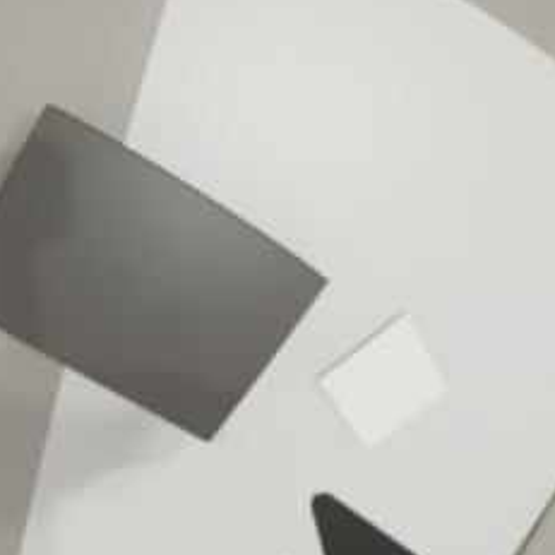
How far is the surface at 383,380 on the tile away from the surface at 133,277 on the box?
13.8 cm.
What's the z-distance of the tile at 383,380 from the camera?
26.4 cm.
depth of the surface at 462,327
27.3 cm.
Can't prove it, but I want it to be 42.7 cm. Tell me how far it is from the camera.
27.3 cm.
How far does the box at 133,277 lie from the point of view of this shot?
19.4 cm.
